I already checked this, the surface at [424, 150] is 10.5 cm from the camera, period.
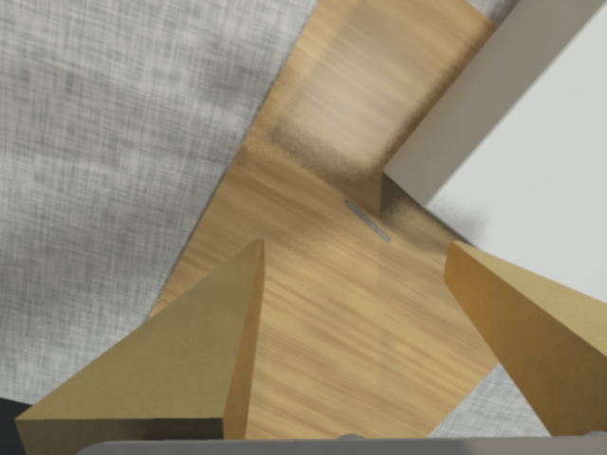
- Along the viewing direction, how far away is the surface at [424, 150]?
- That's 10.5 cm.
